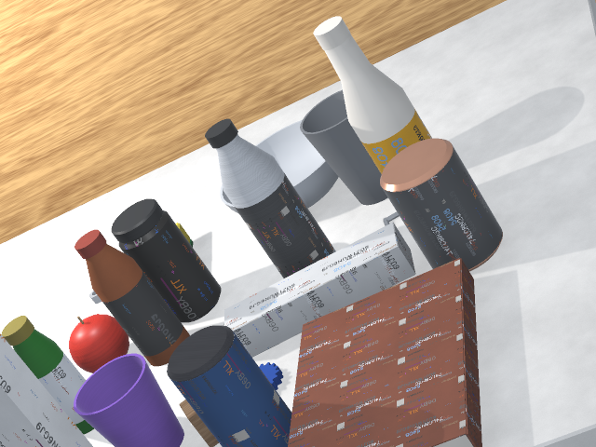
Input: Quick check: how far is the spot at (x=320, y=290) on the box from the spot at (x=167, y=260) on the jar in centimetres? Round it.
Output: 20
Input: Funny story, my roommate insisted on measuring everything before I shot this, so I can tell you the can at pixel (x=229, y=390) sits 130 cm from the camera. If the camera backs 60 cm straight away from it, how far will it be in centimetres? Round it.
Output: 190
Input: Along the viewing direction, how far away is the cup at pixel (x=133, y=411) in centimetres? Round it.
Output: 142
